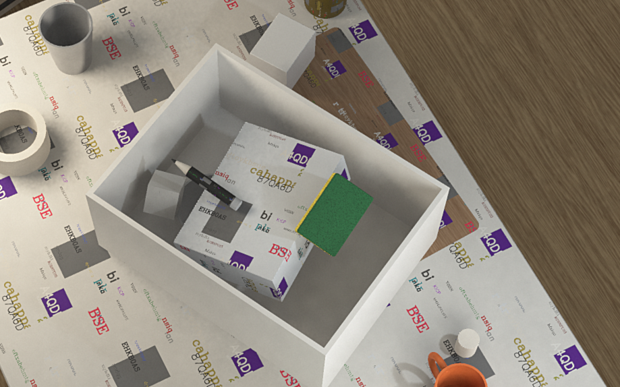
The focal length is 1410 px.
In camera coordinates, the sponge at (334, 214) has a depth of 6.3 feet.
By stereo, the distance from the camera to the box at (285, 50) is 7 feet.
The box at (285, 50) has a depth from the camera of 7 feet.
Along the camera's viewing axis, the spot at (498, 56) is 9.9 feet out.
